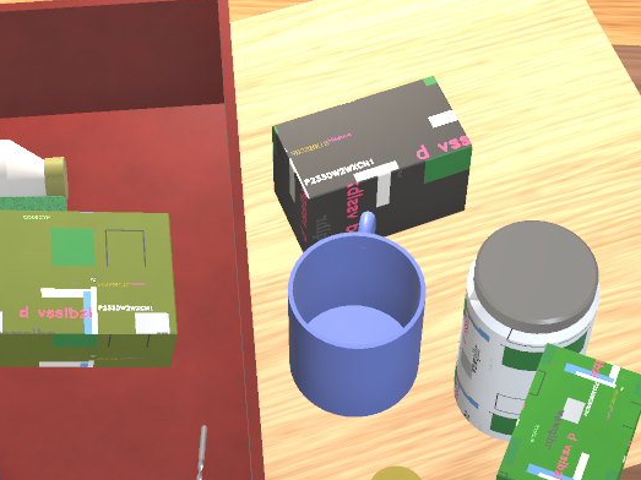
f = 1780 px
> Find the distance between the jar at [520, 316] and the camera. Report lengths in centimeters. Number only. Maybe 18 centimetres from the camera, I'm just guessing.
103.6
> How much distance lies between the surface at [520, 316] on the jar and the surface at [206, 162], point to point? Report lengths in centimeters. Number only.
33
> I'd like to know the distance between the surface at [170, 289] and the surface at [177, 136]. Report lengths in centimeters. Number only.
23.2
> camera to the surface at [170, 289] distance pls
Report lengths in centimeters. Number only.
108.7
